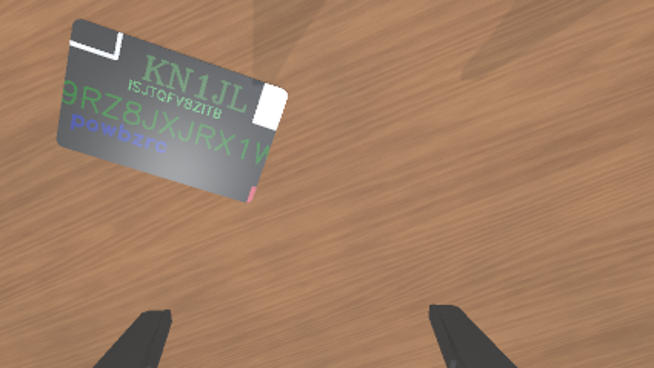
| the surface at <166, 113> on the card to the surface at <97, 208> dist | 5.7 centimeters |
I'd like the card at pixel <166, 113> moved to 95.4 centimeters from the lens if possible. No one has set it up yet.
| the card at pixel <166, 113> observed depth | 21.1 centimeters |
